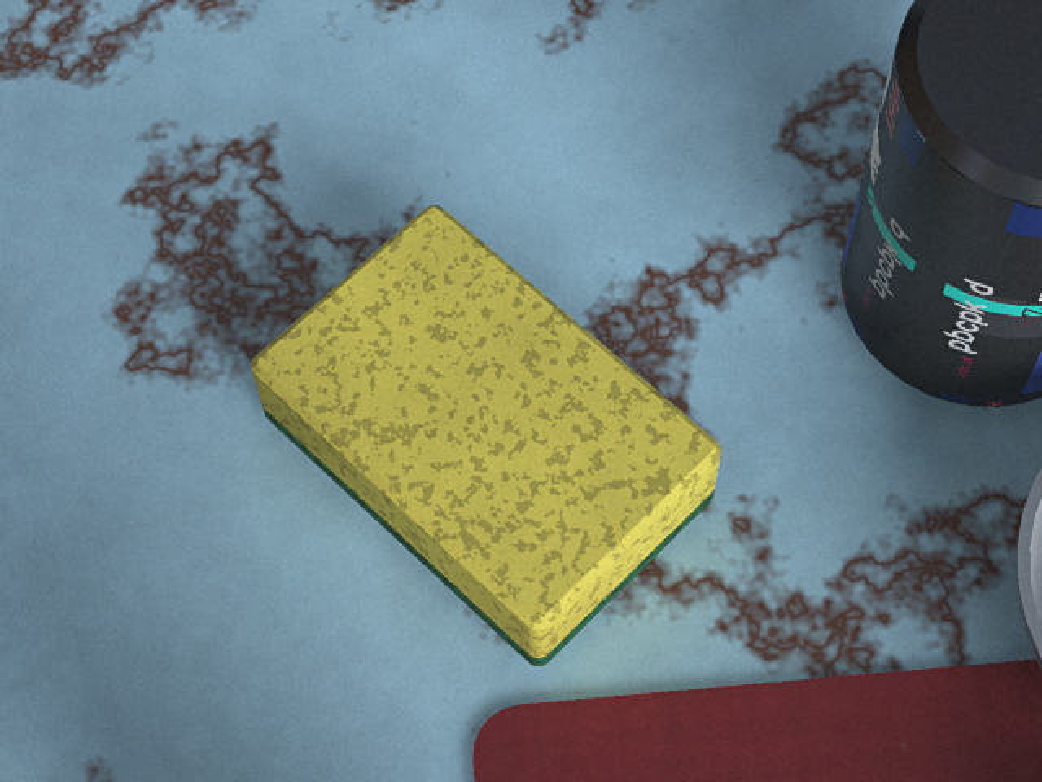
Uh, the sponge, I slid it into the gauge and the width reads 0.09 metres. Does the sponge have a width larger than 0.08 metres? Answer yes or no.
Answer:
Yes.
